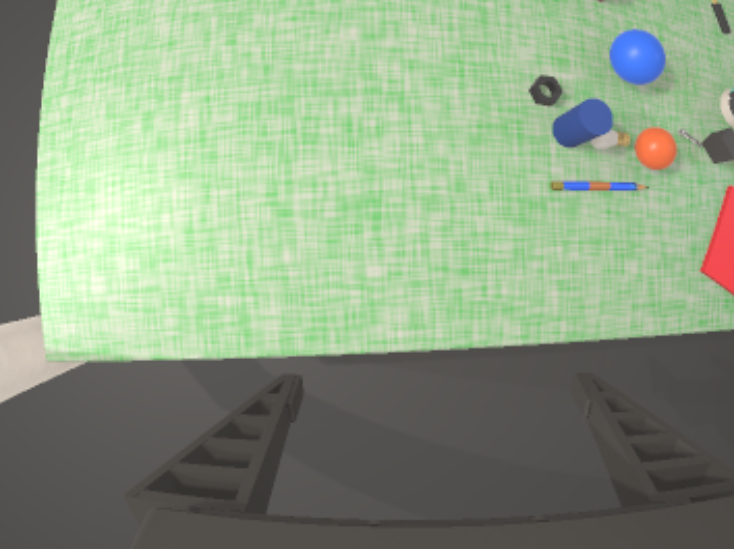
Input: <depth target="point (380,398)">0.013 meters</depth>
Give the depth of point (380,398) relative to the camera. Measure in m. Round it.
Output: That 0.013 meters doesn't fit this picture. I'd estimate 1.1 meters.
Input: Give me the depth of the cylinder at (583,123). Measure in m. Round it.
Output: 0.36 meters
